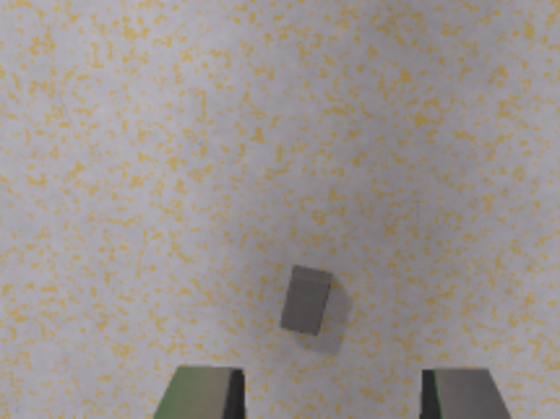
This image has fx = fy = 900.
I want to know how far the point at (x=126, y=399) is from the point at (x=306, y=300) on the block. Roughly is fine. 4 in
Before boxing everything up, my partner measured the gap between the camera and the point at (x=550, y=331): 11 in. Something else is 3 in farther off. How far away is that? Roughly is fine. 14 in
